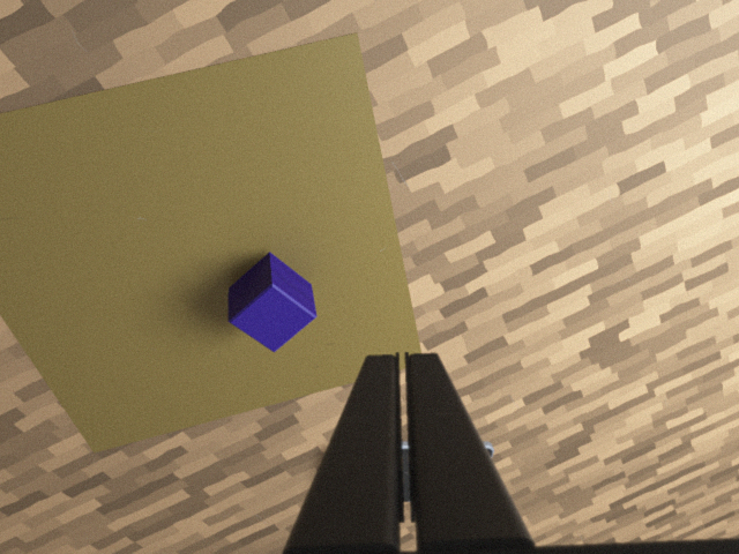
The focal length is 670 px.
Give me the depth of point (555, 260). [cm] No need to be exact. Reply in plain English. Depth: 50 centimetres.
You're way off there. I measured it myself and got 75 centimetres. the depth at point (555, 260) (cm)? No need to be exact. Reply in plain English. That's given as 75 centimetres.
